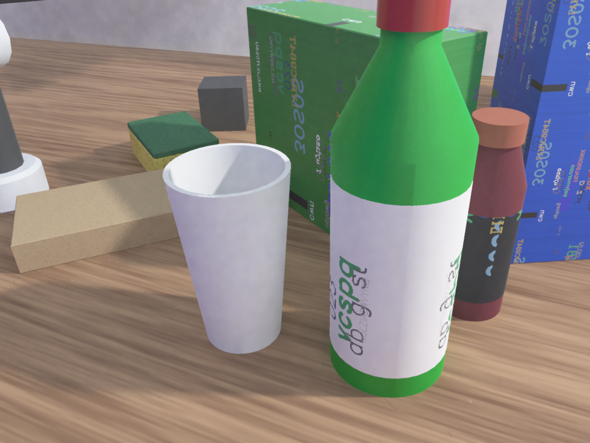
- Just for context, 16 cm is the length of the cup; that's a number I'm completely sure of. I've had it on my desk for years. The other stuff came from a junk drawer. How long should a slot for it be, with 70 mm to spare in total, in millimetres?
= 230
